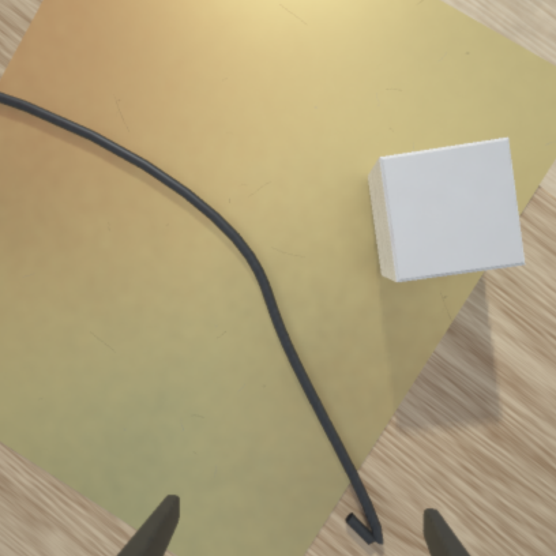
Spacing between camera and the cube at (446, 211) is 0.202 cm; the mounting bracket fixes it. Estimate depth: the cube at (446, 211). It looks closer to 0.202 m, so I'd double-check that 0.202 cm.
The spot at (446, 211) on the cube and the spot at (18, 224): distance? Roughly 0.248 m
